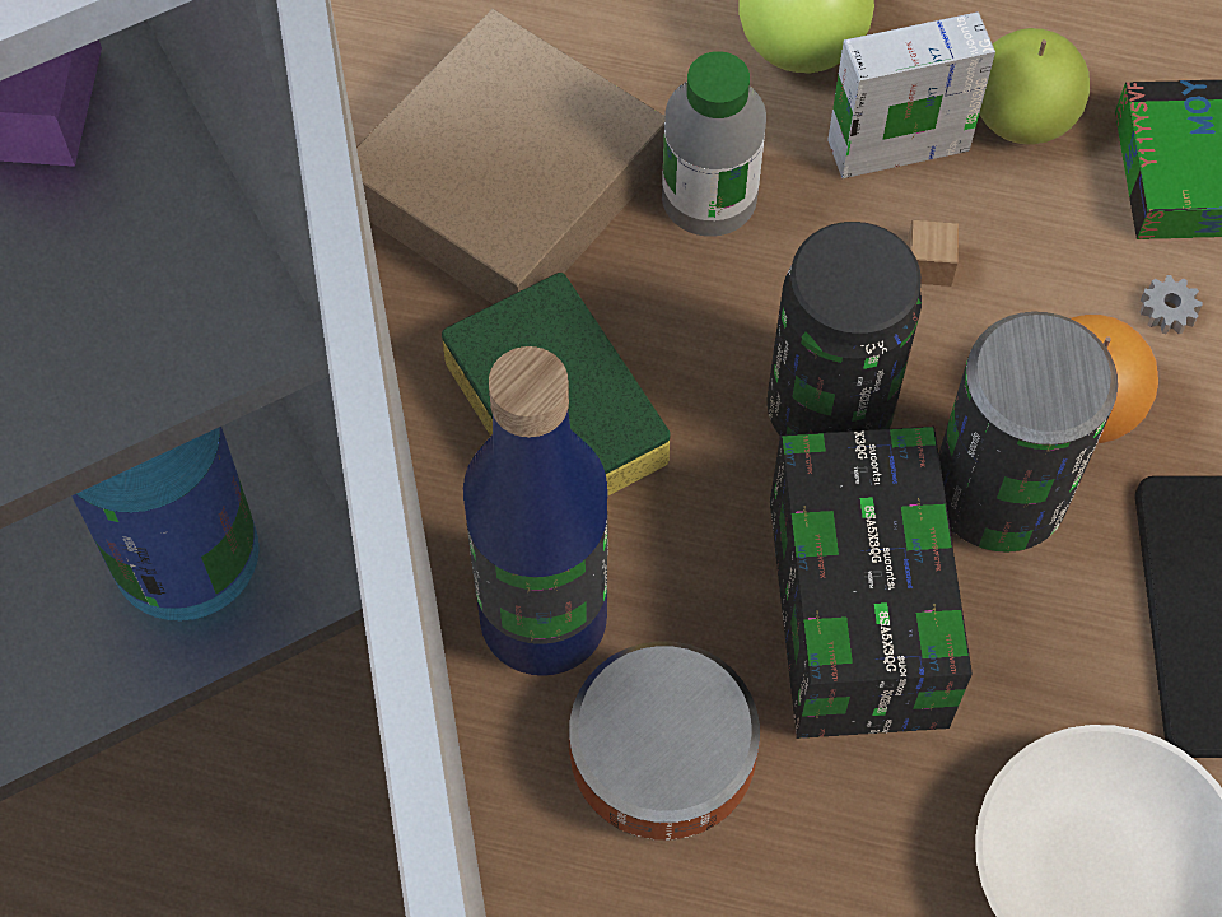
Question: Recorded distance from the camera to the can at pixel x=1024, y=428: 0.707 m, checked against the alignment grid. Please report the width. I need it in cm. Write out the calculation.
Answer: Depth ~ 70.7 cm (your figure)
Edges: (952, 409), (1091, 455)
Size in the image = sqrt((1091 - 952)**2 + (455 - 409)**2) = 146 px
Focal length ~ 2180 px
Real size = depth * size in the image / focal length = 70.7 * 146 / 2180 = 4.7 cm
